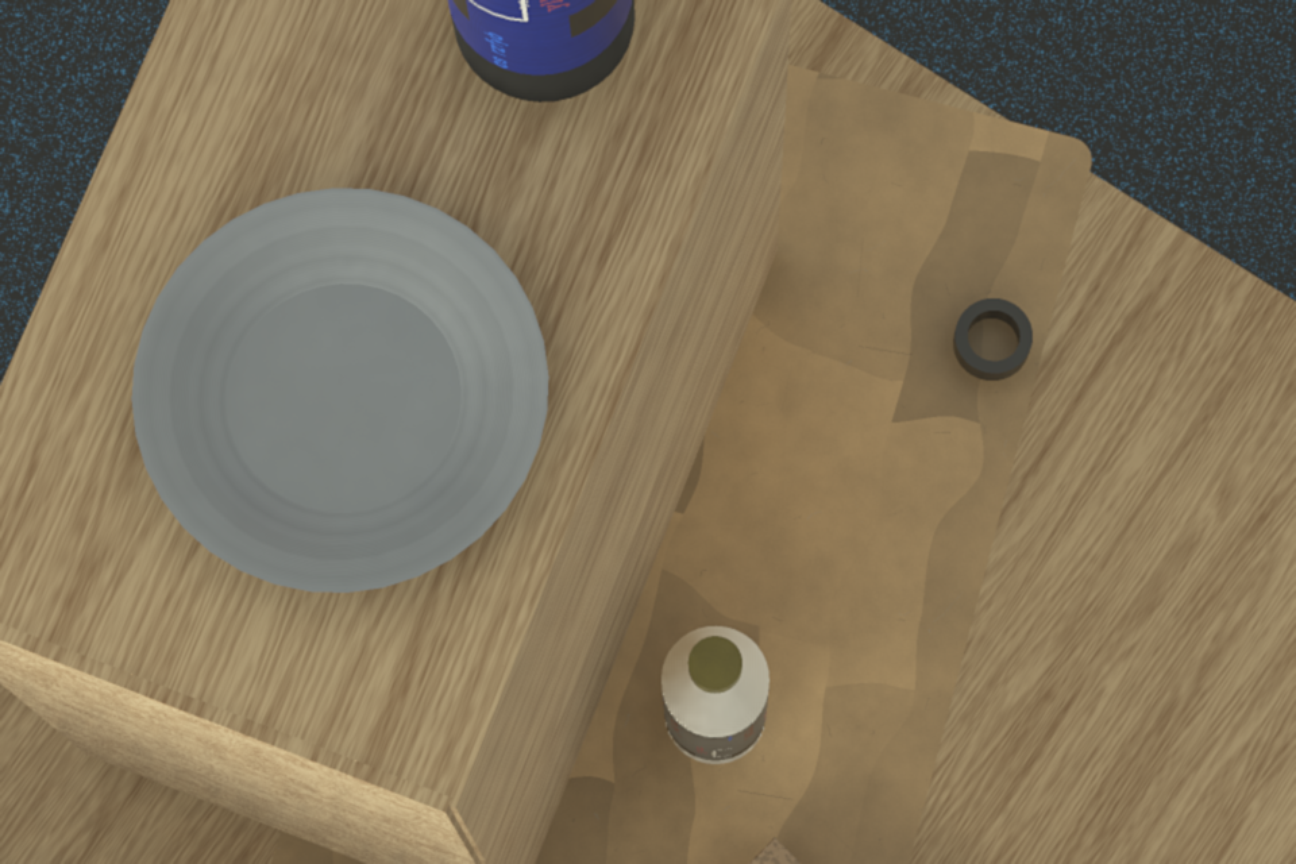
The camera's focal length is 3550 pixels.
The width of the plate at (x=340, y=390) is 0.6 feet.
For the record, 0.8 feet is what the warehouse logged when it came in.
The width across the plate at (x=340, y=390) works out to 0.8 feet.
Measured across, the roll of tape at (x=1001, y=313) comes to 0.2 feet.
